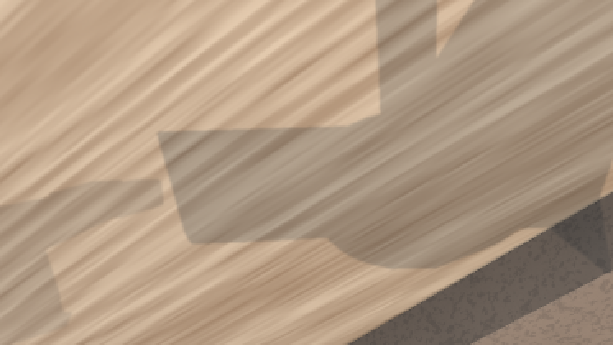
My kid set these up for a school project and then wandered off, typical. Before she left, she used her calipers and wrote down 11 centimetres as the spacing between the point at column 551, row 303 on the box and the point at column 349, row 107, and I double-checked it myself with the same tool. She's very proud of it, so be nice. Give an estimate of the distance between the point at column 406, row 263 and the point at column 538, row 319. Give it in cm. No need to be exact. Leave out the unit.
6
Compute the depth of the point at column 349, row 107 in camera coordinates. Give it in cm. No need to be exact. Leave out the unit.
22
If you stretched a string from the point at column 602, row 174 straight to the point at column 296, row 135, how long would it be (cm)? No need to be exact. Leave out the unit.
12
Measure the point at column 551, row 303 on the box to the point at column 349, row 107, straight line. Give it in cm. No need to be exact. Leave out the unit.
11
